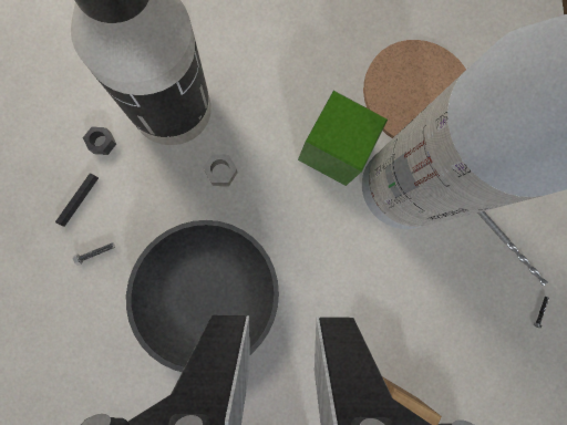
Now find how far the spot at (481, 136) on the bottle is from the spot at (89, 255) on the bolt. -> 22.1 cm or so.
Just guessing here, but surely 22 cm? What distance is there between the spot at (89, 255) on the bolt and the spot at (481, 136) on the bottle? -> I get 22.1 cm.
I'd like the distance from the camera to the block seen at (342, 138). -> 20.8 cm.
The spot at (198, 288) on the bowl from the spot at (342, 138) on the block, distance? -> ~13 cm
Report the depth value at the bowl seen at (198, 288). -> It's 22 cm away.
